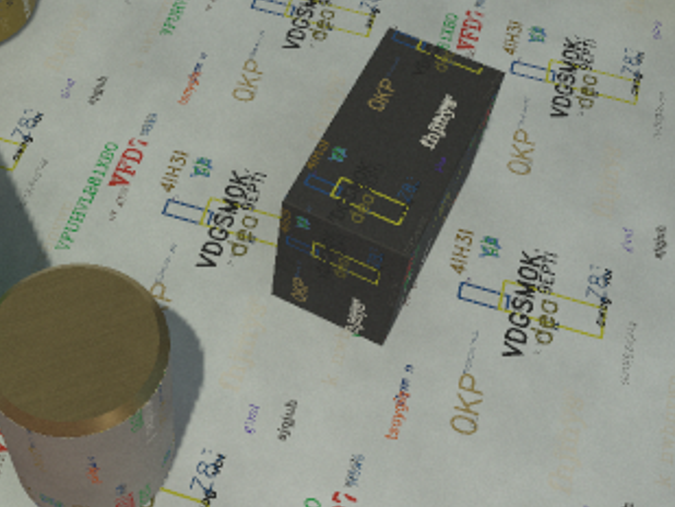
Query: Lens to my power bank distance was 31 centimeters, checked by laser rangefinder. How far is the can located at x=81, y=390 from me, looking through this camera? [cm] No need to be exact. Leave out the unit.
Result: 40
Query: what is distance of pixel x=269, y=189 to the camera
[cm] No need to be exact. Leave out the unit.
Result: 59
